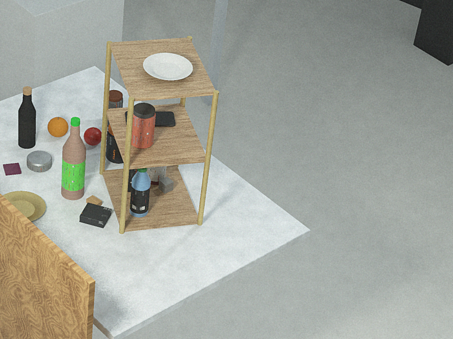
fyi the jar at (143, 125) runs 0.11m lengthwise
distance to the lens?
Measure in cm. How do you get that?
True span: about 11.0 cm, as given
Edges: (141, 148), (145, 102)
Span in the image = sqrt((145 - 141)^2 + (148 - 102)^2) = 46 px
Focal length: about 1200 px
Depth = focal length * true span / span in the image = 1200 * 11.0 / 46 = 287.0 cm
